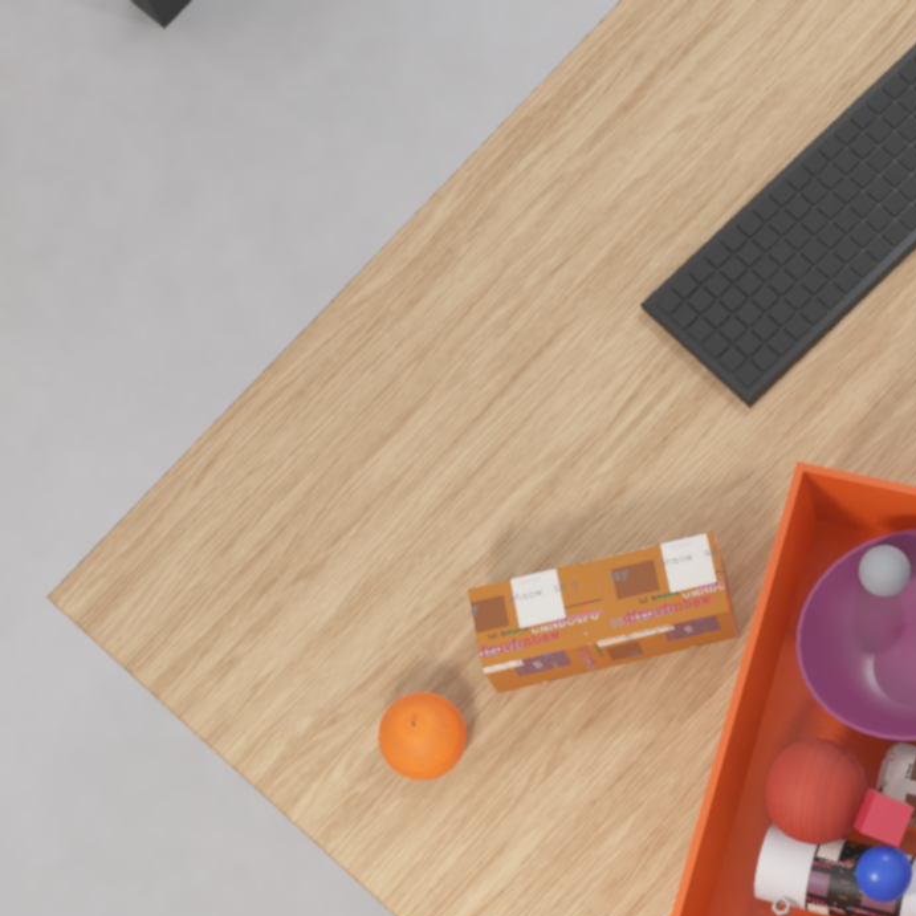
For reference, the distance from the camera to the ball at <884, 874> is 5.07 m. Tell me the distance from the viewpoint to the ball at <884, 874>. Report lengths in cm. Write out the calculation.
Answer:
Distance: about 507.0 cm, as given
So the depth is 507.0 cm.
